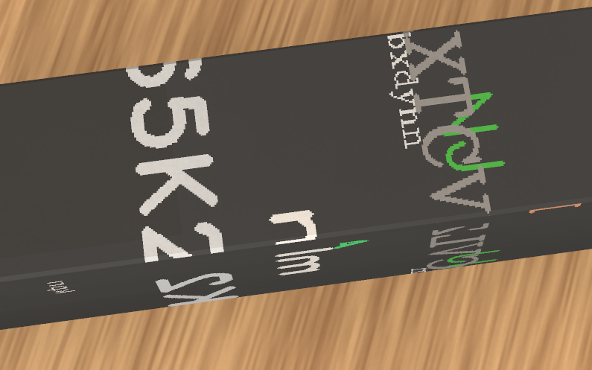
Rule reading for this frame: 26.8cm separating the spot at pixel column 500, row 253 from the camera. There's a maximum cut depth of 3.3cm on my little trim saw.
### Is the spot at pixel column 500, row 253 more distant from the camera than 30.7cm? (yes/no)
No

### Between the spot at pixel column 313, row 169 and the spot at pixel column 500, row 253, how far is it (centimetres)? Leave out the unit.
4.3

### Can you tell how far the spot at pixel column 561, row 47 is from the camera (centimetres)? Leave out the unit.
25.1

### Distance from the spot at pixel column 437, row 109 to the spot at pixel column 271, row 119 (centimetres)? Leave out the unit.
2.7

